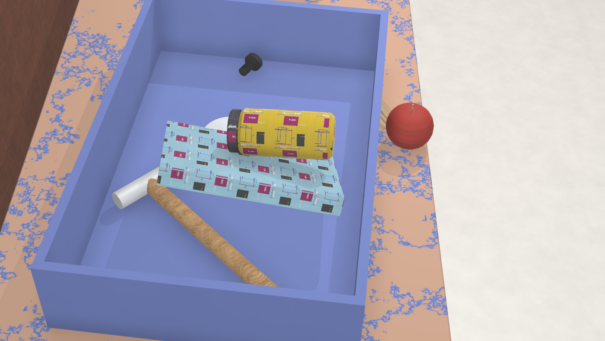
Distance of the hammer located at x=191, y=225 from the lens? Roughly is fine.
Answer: Around 49in.
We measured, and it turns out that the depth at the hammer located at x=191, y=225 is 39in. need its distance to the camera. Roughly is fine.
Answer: 39in.
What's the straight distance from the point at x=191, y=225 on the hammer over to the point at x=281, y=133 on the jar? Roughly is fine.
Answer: Around 6in.
